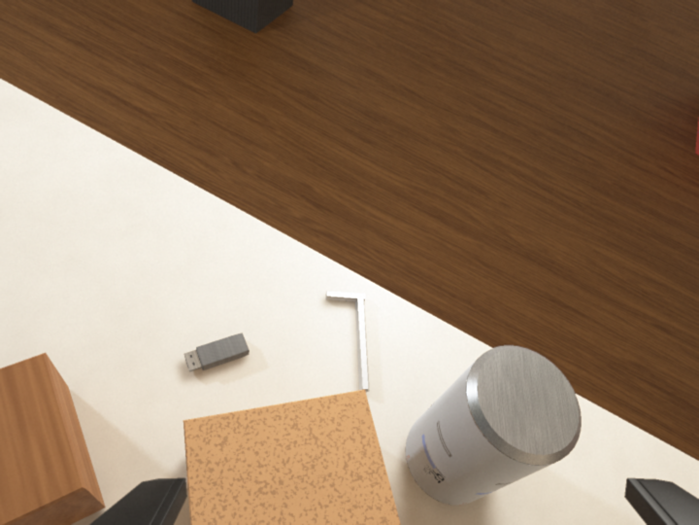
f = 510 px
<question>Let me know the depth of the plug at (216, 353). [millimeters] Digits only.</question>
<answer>373</answer>
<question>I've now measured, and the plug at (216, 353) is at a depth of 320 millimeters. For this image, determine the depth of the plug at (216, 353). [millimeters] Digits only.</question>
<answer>320</answer>
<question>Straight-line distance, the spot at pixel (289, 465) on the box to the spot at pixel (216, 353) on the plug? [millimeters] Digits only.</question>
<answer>102</answer>
